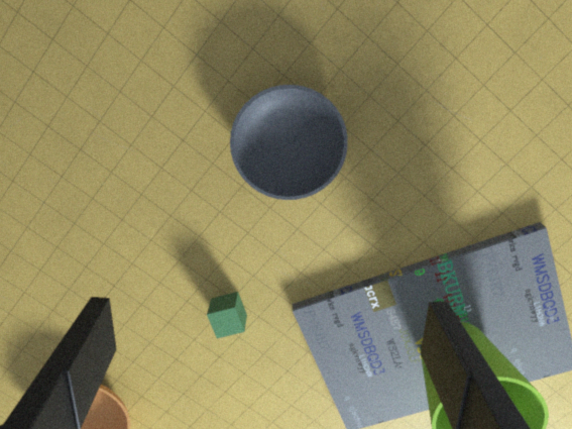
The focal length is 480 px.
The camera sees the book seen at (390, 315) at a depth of 453 millimeters.
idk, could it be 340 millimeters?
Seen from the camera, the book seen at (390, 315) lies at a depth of 453 millimeters.
